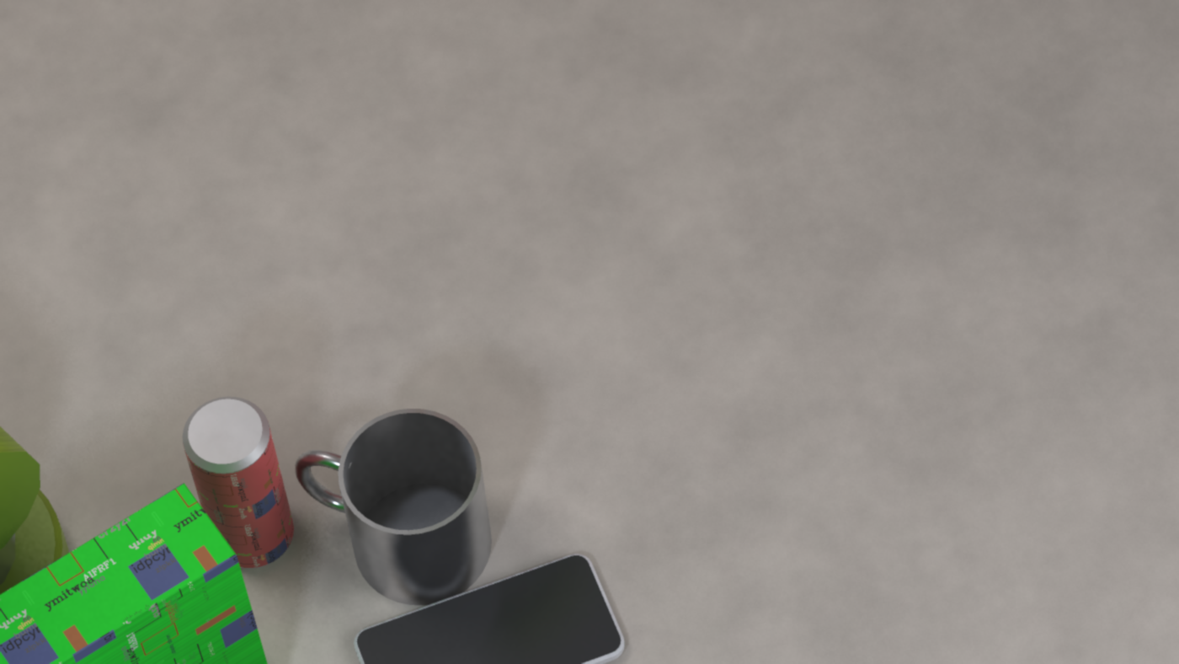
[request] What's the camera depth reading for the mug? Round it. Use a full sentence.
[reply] The mug is at a depth of 7 ft.
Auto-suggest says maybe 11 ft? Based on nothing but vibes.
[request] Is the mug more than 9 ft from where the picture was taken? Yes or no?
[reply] no
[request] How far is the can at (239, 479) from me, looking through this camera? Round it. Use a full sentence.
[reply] Measured from the camera, the can at (239, 479) is 7 ft away.
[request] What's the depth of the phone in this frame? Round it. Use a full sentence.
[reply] In camera coordinates, the phone has a depth of 7 ft.
